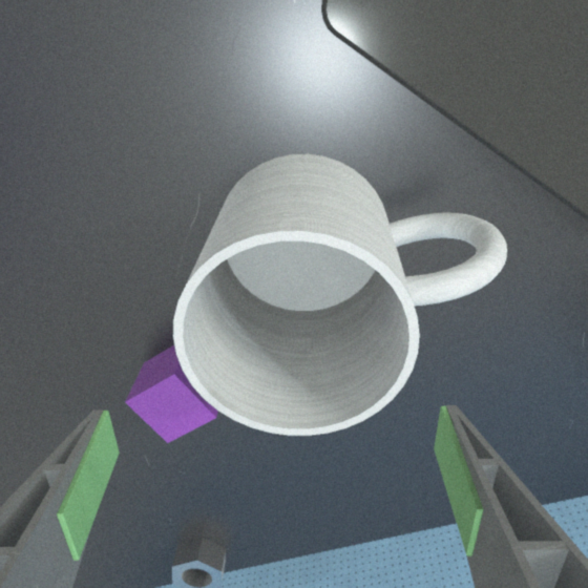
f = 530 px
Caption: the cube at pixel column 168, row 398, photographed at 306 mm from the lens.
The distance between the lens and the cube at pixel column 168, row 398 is 306 mm.
